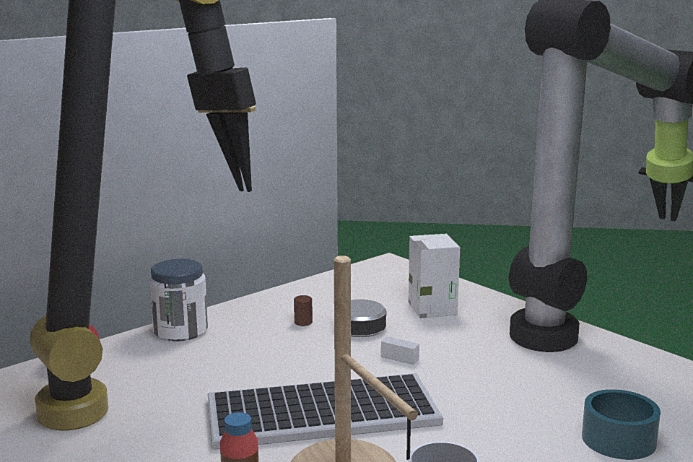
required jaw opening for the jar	0.09 metres
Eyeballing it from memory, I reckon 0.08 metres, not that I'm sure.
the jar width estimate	0.09 metres
